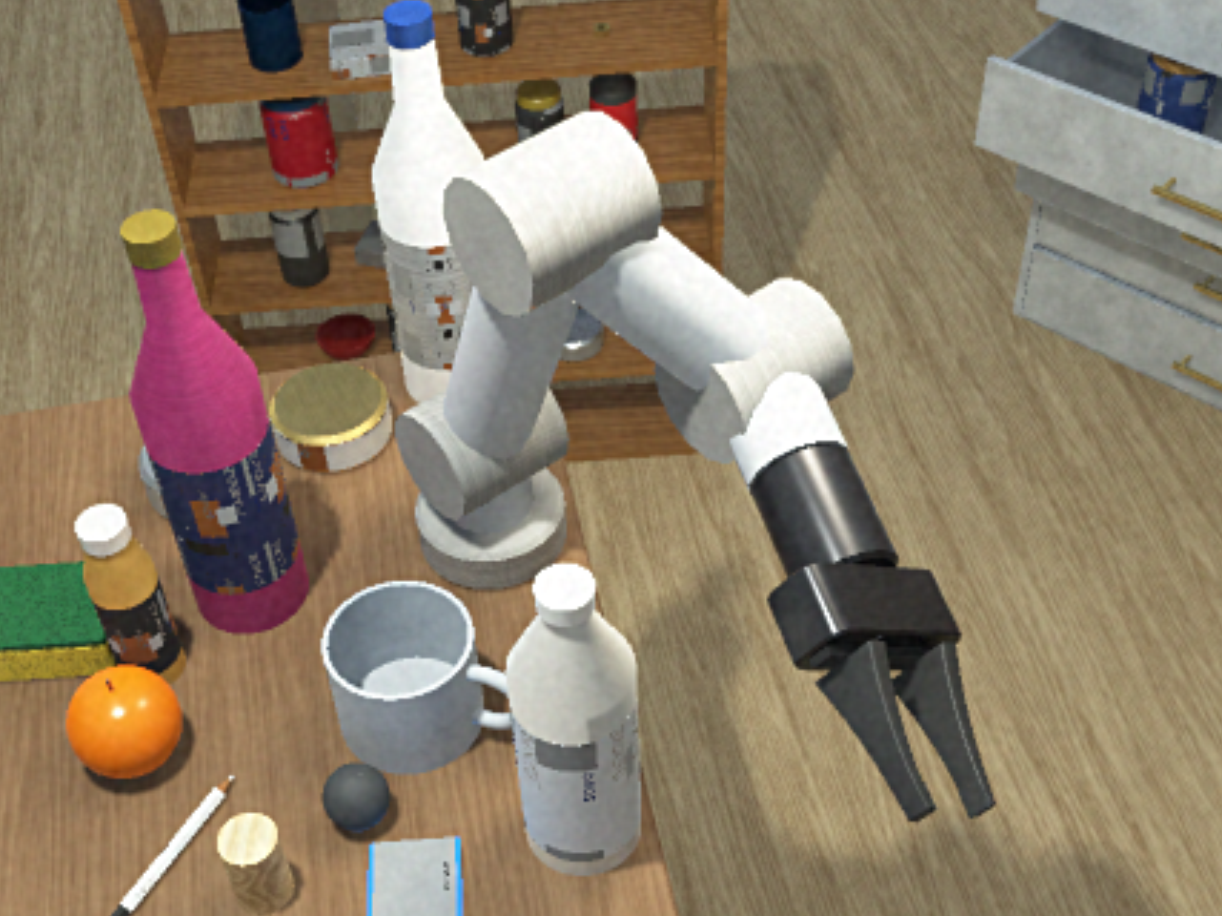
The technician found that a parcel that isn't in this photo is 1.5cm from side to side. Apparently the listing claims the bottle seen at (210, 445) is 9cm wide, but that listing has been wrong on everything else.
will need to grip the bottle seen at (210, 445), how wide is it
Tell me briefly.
Somewhere near 7.3cm.
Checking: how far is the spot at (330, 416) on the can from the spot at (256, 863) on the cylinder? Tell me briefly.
Approximately 37.5cm.
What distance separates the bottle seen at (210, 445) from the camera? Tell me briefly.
Looks like 98.3cm.
